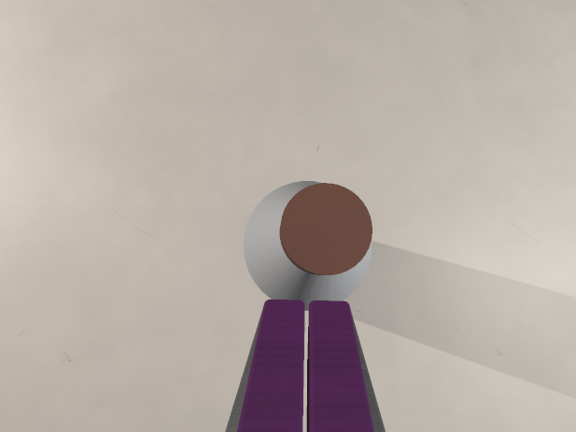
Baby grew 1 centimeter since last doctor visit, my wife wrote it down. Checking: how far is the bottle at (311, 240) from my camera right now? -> The camera is separated from the bottle at (311, 240) by 11 centimeters.
